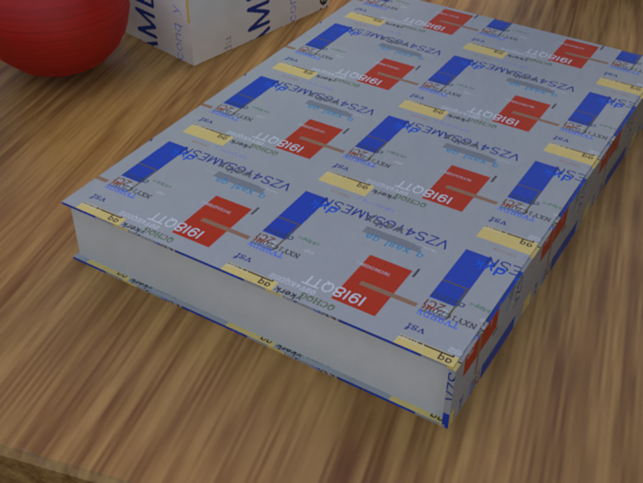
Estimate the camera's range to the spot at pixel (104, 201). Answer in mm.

approximately 300mm

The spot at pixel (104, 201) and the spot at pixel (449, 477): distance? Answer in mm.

approximately 142mm

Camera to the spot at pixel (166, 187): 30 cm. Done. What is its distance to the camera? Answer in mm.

300mm

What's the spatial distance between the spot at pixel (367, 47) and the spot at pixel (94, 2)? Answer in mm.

approximately 115mm

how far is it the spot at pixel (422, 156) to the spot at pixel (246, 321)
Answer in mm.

approximately 88mm

